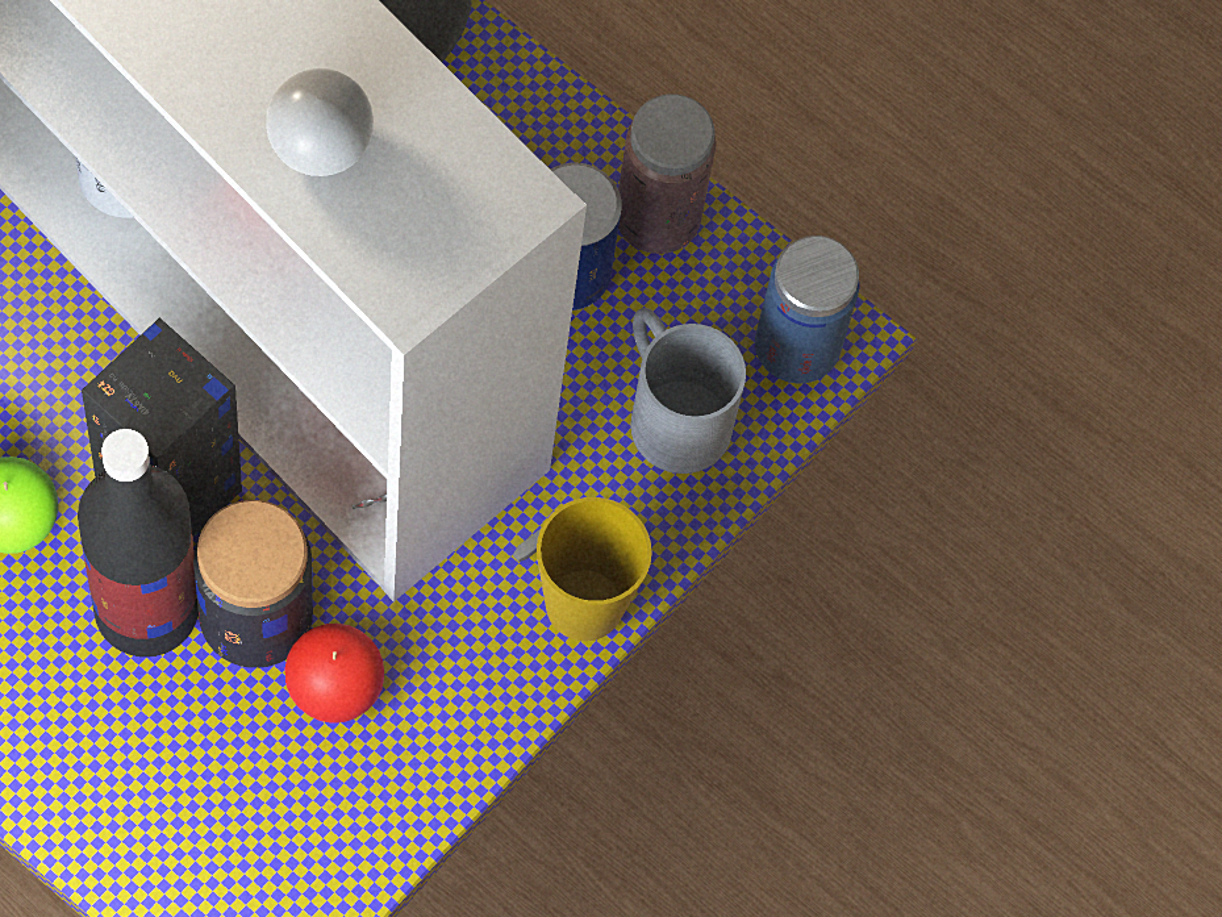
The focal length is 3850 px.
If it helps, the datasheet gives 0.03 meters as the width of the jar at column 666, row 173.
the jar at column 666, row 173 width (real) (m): 0.03
